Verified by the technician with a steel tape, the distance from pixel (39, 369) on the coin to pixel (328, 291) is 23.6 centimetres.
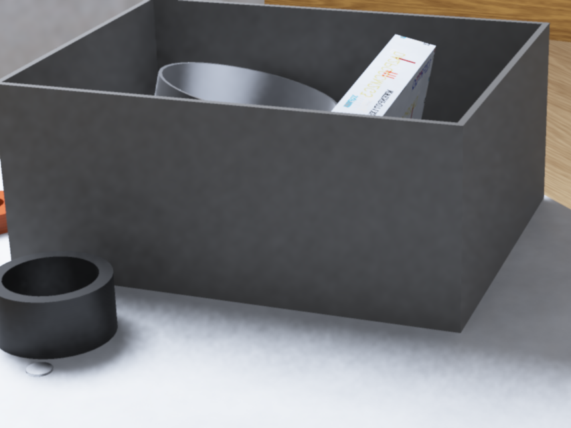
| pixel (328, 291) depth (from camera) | 122.5 centimetres |
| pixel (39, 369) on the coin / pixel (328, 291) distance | 23.6 centimetres |
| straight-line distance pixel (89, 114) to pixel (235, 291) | 18.7 centimetres |
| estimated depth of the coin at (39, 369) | 115.7 centimetres |
